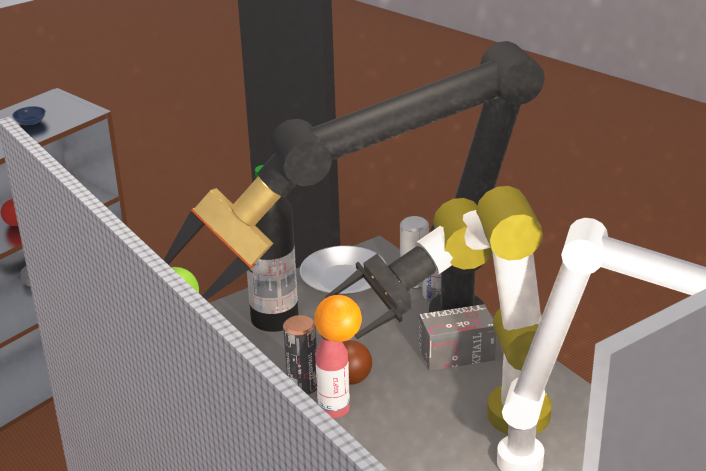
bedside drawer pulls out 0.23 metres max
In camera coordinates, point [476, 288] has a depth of 3.9 metres.
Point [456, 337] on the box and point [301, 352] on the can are 0.3 metres apart.
